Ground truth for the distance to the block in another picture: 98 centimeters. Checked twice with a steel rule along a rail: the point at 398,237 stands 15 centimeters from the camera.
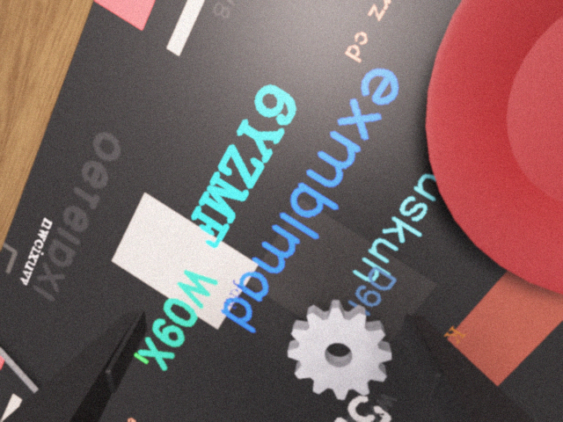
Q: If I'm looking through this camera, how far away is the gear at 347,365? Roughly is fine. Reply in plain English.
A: The gear at 347,365 sits 16 centimeters from the camera.
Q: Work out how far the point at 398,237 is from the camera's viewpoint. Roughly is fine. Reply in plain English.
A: Measured from the camera, the point at 398,237 is 15 centimeters away.
